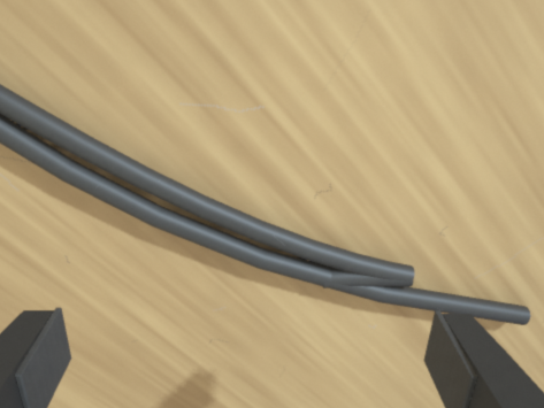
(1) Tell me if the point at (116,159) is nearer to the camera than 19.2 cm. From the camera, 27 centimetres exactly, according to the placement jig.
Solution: No
